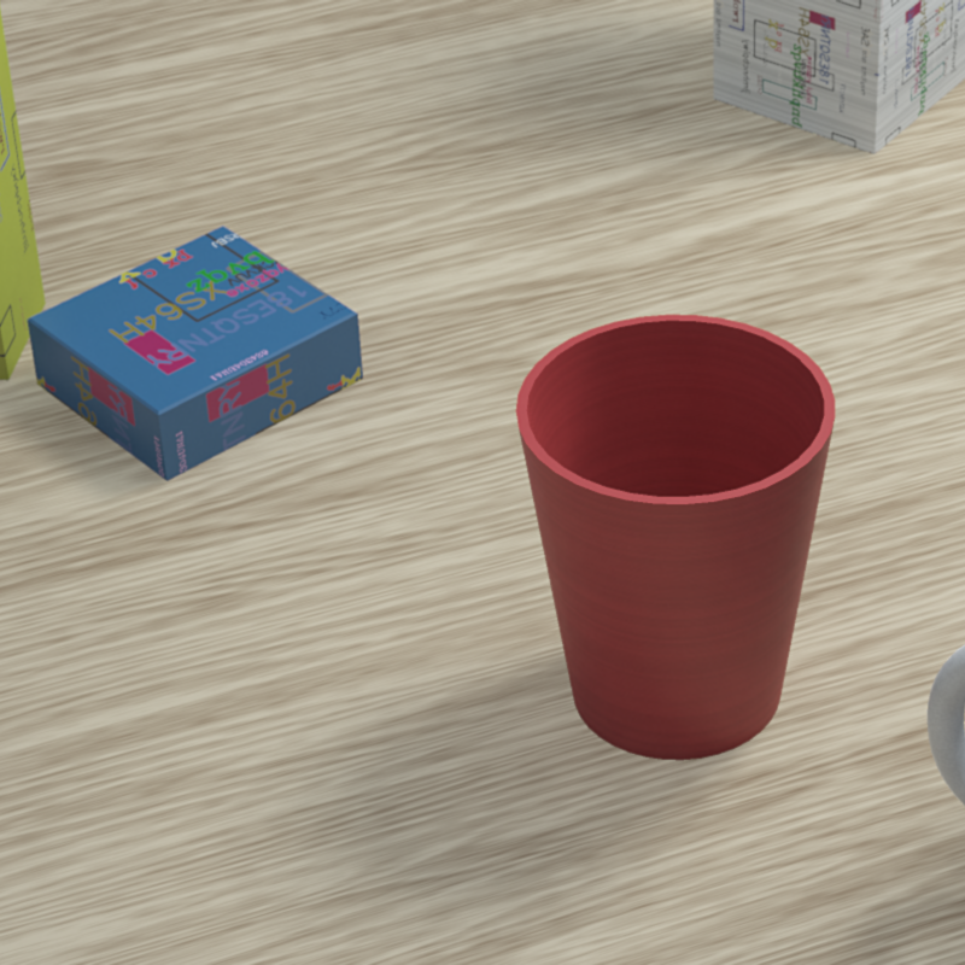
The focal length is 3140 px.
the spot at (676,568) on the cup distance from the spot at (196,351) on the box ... 23.7 cm
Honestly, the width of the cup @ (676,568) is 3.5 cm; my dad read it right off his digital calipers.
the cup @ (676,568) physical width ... 3.5 cm
